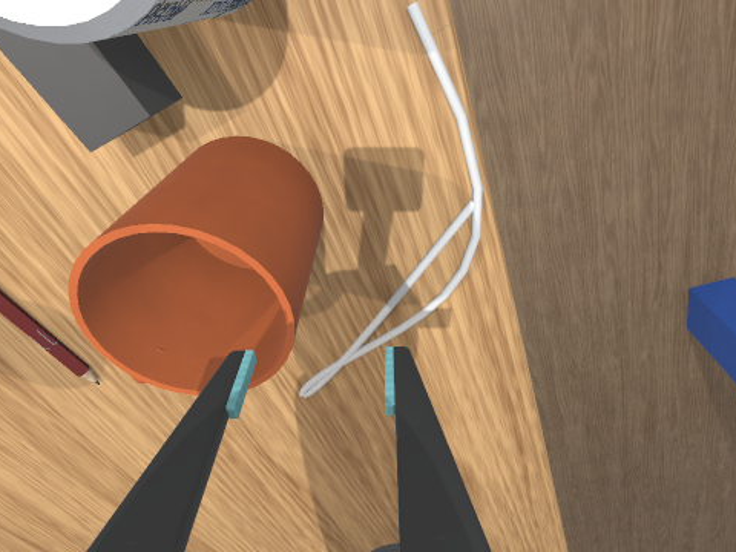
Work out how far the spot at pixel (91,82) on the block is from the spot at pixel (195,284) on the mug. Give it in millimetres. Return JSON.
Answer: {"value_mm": 102}
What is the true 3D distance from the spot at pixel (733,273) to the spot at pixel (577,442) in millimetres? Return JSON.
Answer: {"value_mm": 804}
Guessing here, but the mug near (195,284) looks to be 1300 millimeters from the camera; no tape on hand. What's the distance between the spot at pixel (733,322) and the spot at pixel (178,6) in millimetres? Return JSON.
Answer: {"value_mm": 1401}
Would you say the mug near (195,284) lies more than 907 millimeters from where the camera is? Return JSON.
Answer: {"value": false}
